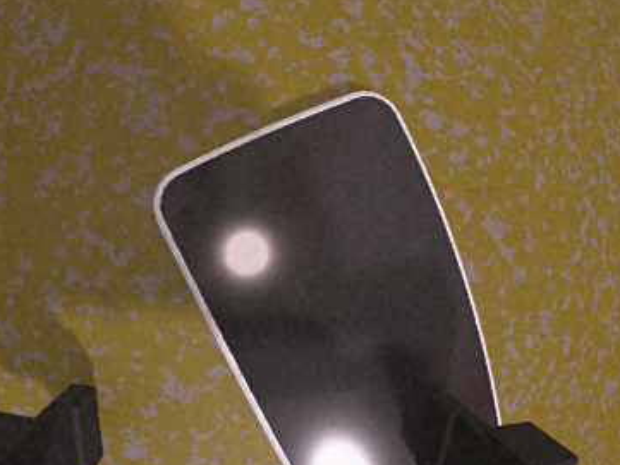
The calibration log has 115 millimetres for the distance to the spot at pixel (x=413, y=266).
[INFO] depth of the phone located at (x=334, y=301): 110 millimetres
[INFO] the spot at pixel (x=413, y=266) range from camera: 115 millimetres
